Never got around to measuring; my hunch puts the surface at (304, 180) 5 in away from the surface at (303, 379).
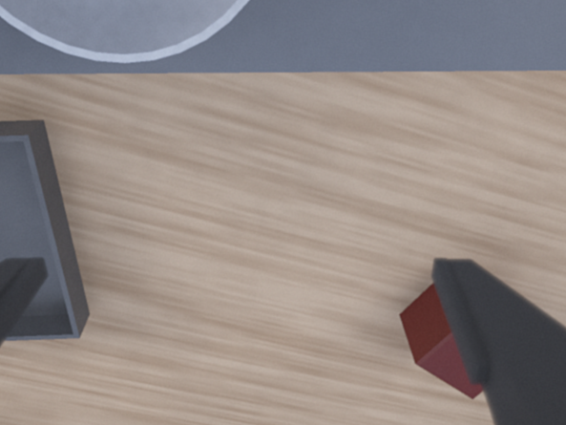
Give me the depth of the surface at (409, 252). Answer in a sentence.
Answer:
The camera is 12.2 in from the surface at (409, 252).
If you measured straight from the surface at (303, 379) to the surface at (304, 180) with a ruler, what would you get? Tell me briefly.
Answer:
Estimated: 5.3 in.
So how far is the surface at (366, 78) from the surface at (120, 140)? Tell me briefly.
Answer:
Roughly 4.7 in.
